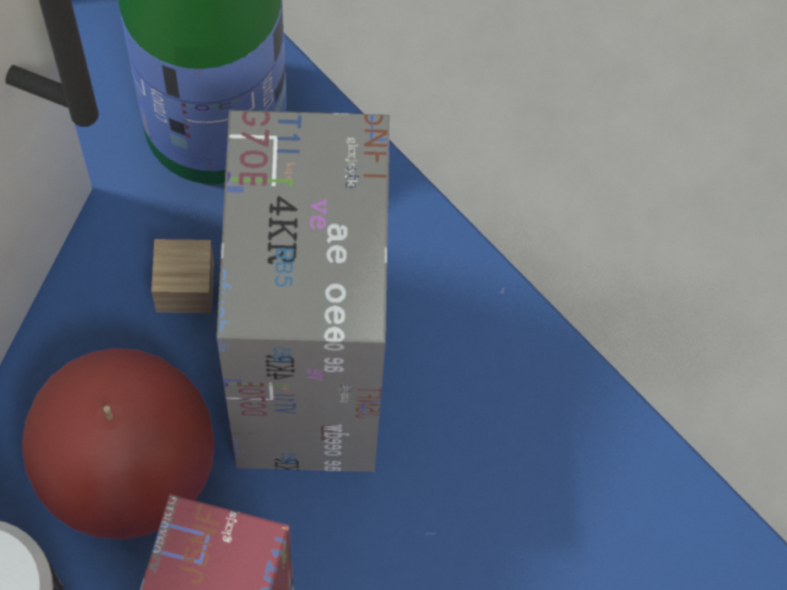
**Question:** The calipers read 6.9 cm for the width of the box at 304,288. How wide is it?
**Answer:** The answer is 6.9 cm.

